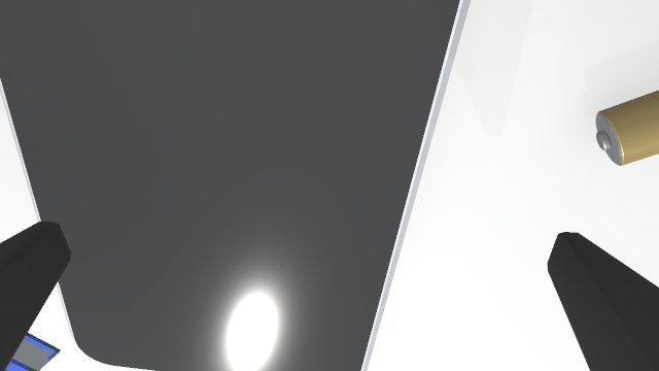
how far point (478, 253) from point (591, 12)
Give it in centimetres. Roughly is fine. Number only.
5
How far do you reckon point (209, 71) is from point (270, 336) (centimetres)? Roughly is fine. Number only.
7
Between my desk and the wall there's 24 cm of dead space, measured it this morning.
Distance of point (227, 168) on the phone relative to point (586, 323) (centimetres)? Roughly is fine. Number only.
6
